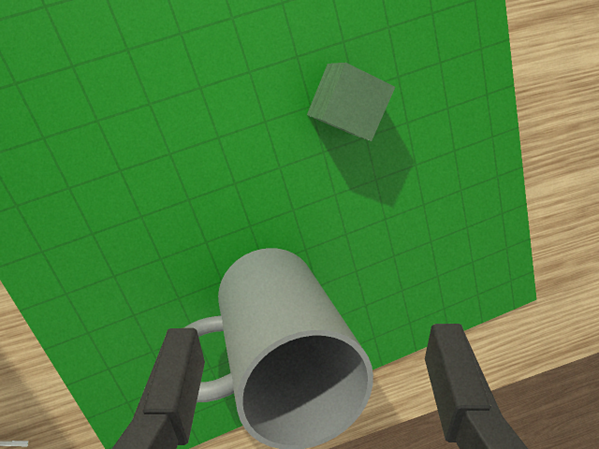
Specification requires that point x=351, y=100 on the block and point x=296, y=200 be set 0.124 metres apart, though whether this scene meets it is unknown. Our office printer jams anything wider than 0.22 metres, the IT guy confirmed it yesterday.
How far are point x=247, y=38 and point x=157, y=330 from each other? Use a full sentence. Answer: The vector from point x=247, y=38 to point x=157, y=330 has a length of 0.201 metres.
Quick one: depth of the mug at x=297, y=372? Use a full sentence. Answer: The distance from the camera to the mug at x=297, y=372 is 0.29 metres.
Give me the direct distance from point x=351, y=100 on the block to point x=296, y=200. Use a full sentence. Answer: Point x=351, y=100 on the block and point x=296, y=200 are 0.08 metres apart.
